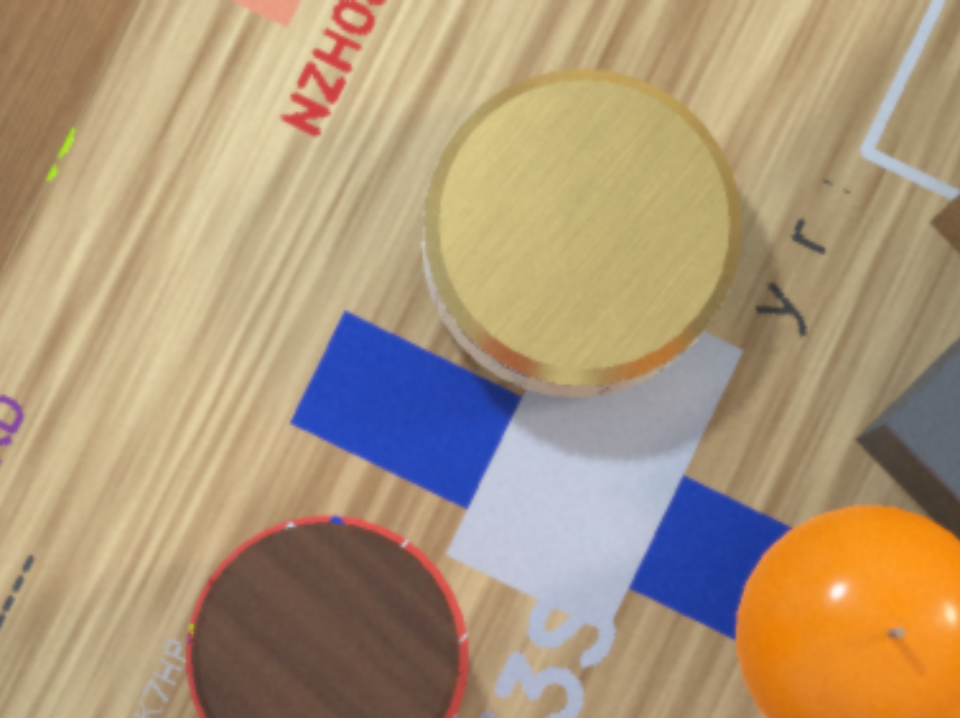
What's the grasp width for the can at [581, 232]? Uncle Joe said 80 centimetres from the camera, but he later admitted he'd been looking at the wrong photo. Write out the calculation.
Depth ≈ 65.3 cm
Edge pixels: (464, 347), (693, 118)
Size in the image = √((693 - 464)² + (347 - 118)²) = 324 px
Focal length ≈ 2460 px
Physical size = depth · size in the image / focal length = 65.3 · 324 / 2460 = 8.6 cm
